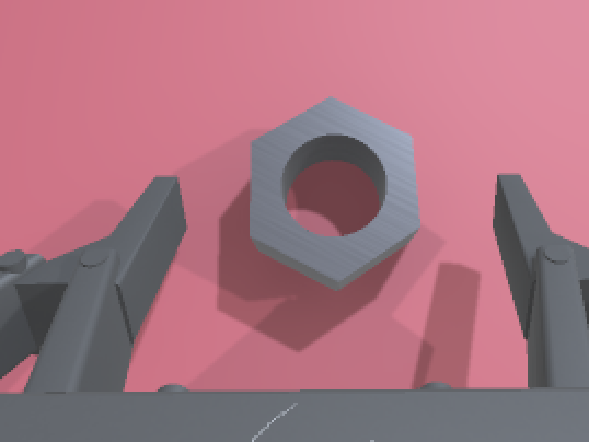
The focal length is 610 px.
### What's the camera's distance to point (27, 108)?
Close to 17.2 cm.

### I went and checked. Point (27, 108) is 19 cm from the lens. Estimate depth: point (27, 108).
It's 19 cm away.

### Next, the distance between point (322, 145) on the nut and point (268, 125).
2.5 cm

